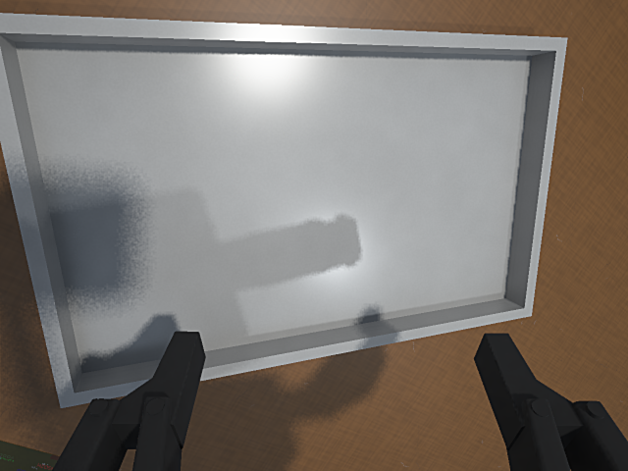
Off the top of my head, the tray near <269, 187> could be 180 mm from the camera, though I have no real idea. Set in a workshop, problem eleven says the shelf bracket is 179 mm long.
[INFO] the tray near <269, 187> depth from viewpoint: 169 mm.
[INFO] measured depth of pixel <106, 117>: 145 mm.
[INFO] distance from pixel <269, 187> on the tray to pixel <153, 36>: 67 mm.
